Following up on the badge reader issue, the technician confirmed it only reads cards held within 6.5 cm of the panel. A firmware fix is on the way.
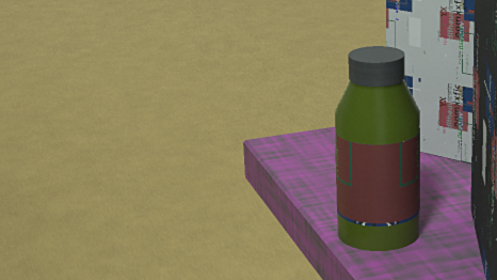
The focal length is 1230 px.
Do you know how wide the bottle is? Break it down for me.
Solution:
Depth ~ 66.2 cm
Edges: (335, 148), (419, 148)
Size in pixels = 419 - 335 = 84 px
Actual size = depth * size in pixels / focal length = 66.2 * 84 / 1230 = 4.5 cm
